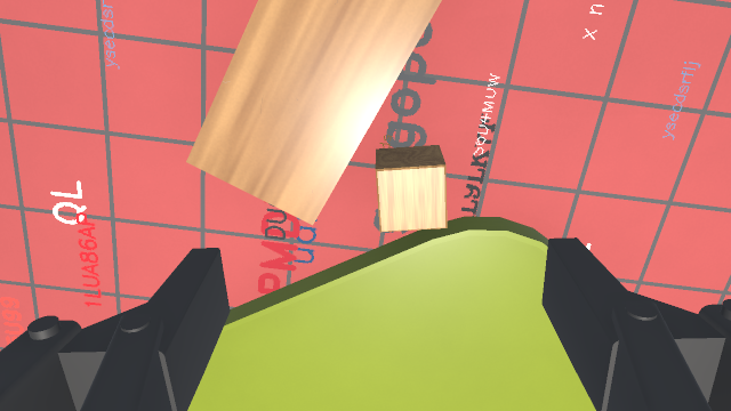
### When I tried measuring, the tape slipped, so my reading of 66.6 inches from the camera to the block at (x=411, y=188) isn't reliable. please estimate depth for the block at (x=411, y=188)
The z-distance from the camera to the block at (x=411, y=188) is 7.2 inches.

